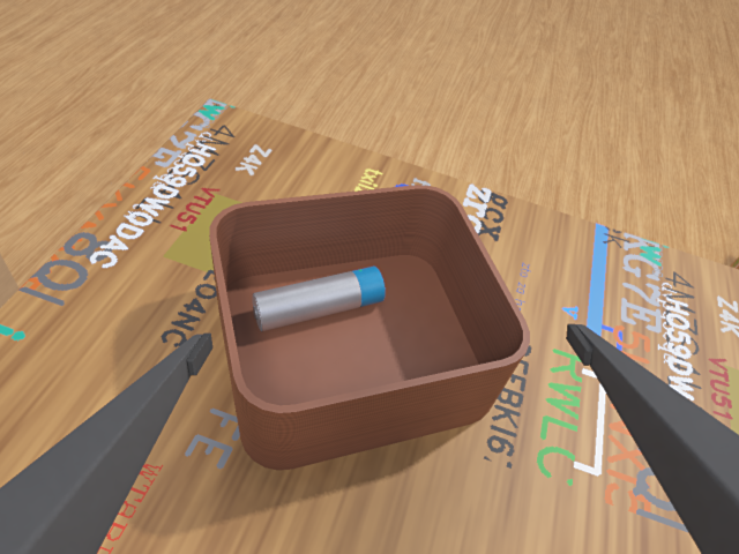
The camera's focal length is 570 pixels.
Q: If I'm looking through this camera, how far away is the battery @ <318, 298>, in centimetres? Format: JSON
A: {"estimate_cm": 30}
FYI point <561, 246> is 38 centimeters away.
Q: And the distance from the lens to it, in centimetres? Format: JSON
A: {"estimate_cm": 38}
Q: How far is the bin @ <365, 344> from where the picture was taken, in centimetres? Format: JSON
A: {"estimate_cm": 31}
